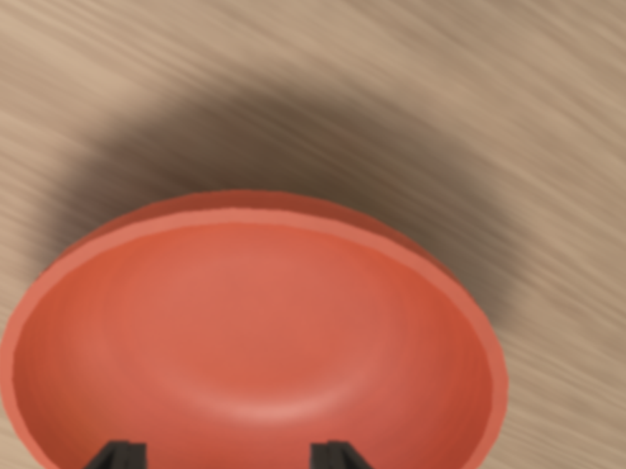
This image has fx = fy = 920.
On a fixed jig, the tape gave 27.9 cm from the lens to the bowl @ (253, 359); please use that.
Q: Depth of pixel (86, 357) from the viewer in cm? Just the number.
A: 26.6
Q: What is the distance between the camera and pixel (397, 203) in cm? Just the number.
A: 24.9
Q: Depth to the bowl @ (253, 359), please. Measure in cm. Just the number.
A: 27.9
